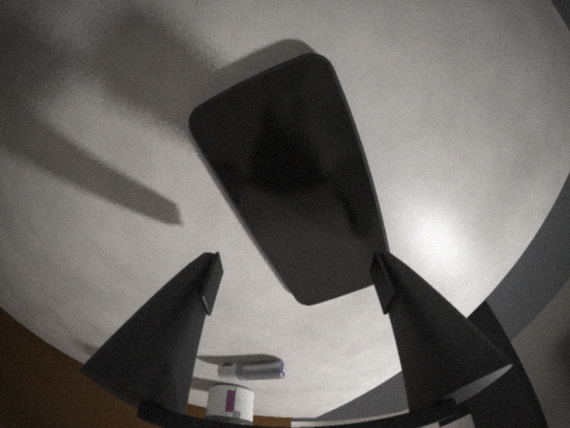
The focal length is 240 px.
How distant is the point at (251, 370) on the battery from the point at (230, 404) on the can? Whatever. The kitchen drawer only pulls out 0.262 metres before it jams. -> 0.101 metres
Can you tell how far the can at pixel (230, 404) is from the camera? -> 0.237 metres
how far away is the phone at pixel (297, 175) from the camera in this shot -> 0.107 metres
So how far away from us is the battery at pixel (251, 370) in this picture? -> 0.207 metres
